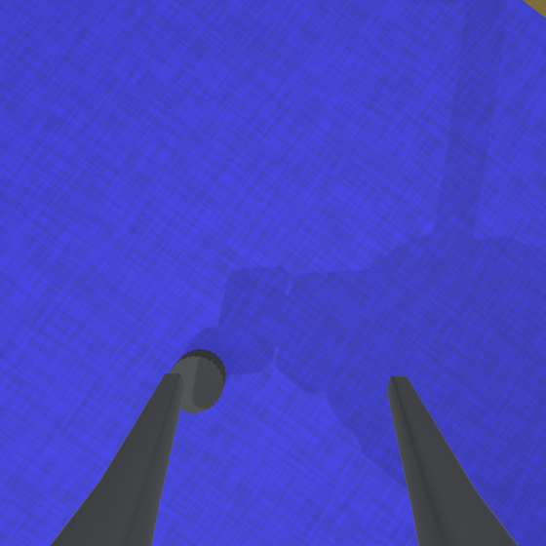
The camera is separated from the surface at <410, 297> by 181 mm.
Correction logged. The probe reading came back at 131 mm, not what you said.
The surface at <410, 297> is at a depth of 131 mm.
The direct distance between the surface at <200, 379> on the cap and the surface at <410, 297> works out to 81 mm.
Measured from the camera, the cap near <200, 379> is 114 mm away.
